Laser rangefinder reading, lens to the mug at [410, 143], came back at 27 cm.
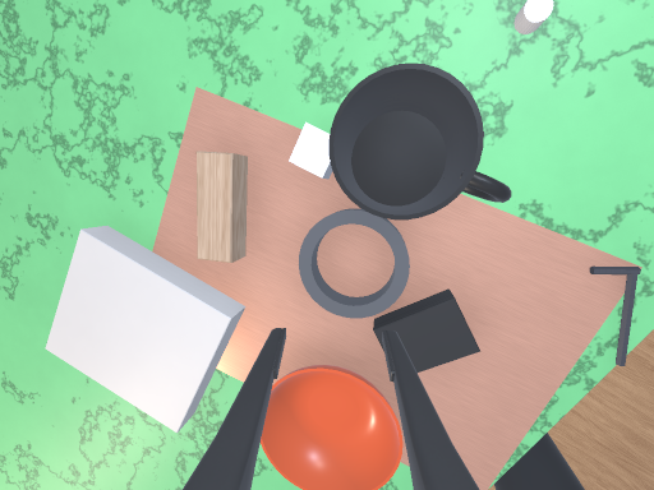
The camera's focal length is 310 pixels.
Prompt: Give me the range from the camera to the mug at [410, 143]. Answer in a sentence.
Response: The depth is 27 cm.

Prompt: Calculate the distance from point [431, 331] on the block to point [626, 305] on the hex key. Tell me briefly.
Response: Straight line: 16.2 cm.

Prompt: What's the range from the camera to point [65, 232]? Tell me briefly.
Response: 36.2 cm.

